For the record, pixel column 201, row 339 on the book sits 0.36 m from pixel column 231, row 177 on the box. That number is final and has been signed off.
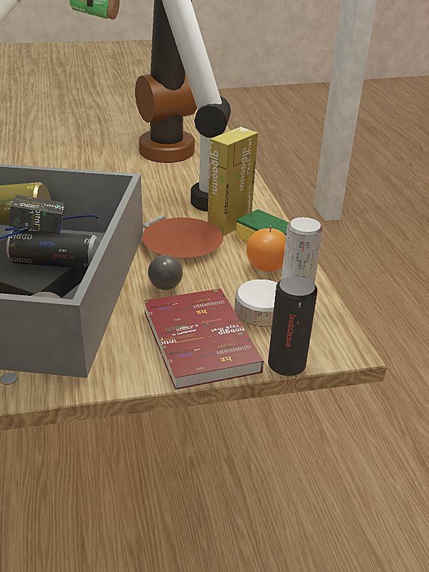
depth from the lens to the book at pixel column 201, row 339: 0.905 m
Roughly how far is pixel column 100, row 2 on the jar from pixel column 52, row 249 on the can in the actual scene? 0.925 m
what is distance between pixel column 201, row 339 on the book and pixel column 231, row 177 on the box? 0.36 m
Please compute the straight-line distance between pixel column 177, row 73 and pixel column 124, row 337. 0.692 m
